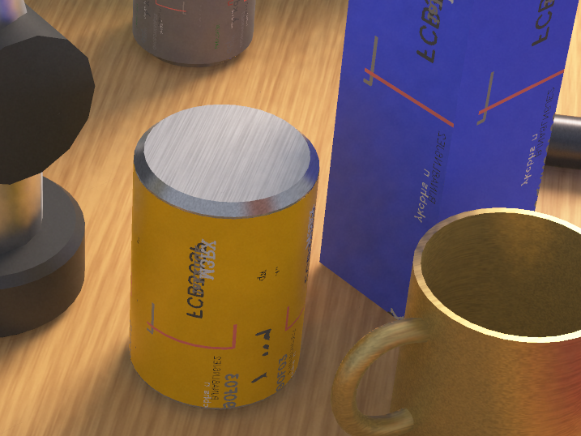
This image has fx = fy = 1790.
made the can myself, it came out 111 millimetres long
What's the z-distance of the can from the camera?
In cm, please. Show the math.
True size = 11.1 cm (from the question)
Edges: (220, 409), (227, 104)
Apparent size = sqrt((227 - 220)^2 + (409 - 104)^2) = 305 px
Distance from the camera = focal length * true size / apparent size = 1790 * 11.1 / 305 = 65.1 cm
